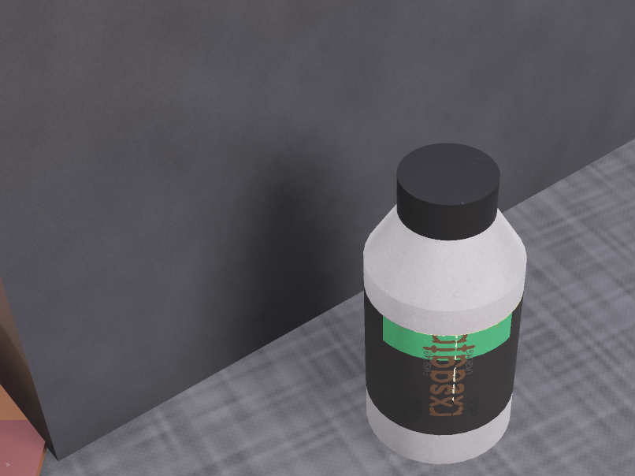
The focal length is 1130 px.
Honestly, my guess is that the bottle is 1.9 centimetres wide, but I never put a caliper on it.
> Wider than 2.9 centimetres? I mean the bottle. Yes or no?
yes
